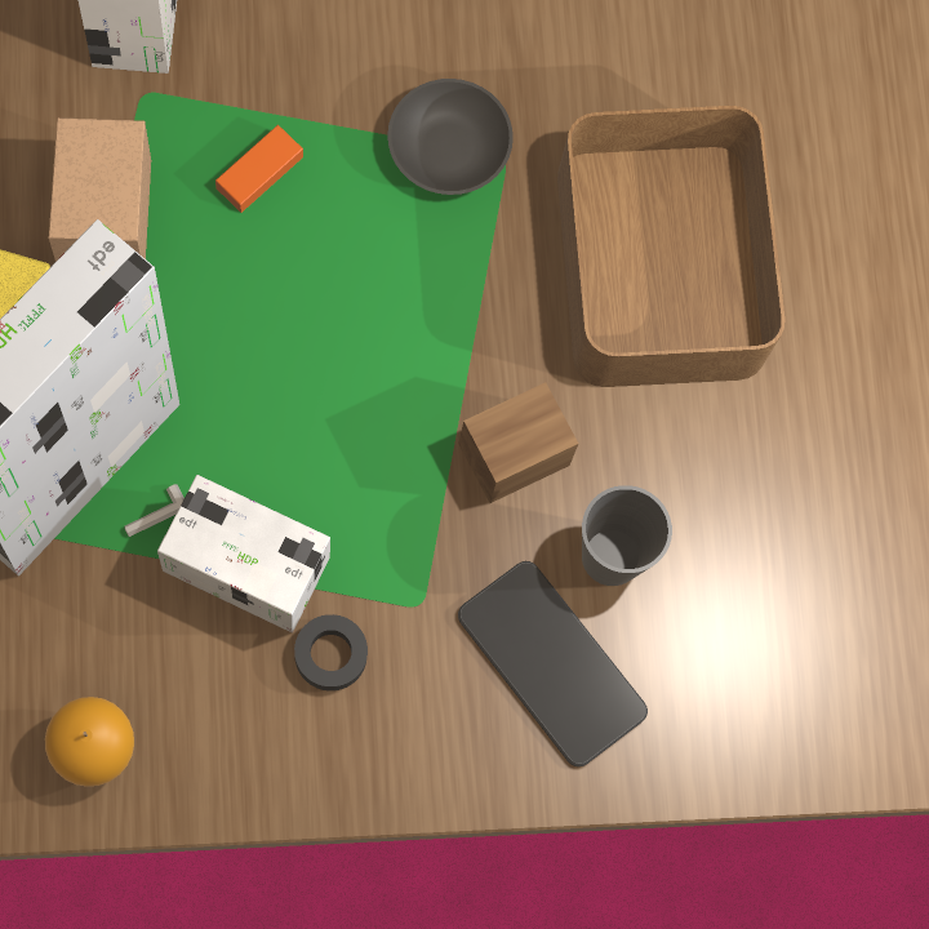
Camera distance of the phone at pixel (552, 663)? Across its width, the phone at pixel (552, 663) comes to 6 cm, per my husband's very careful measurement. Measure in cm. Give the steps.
Real span = 6.0 cm (as stated)
Opposite edges: (515, 692), (590, 633)
Apparent span = sqrt((590 - 515)^2 + (692 - 633)^2) = 95 px
Focal length ≈ 2330 px
Distance from the camera = focal length * real span / apparent span = 2330 * 6.0 / 95 = 147.2 cm
